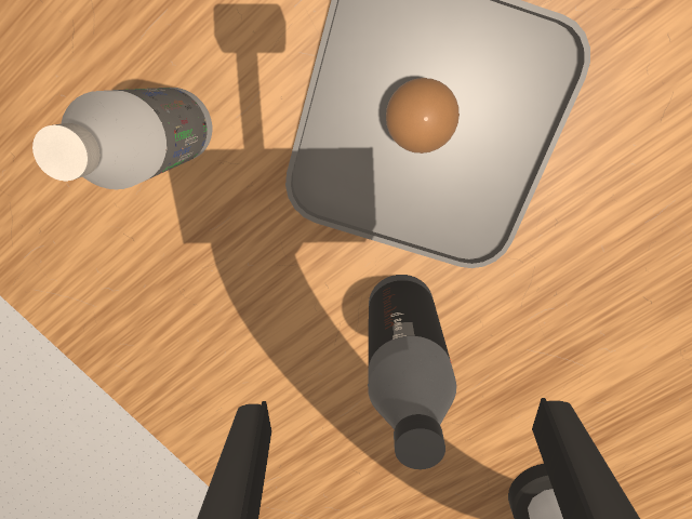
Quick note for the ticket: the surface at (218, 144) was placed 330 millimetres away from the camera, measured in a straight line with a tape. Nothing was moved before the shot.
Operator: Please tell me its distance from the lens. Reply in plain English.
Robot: 330 millimetres.
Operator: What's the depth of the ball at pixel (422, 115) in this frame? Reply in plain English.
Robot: It's 274 millimetres away.
